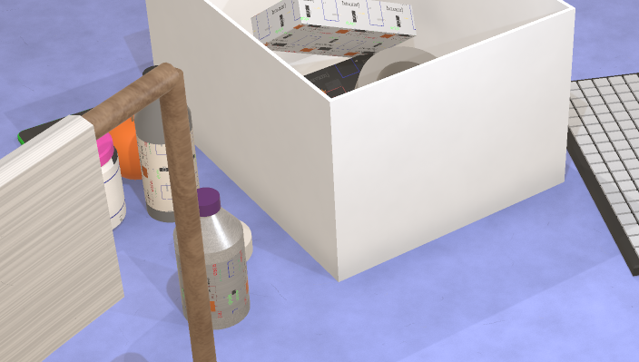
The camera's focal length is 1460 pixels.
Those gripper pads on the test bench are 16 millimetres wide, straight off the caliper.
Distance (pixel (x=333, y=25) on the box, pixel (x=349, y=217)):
269 millimetres
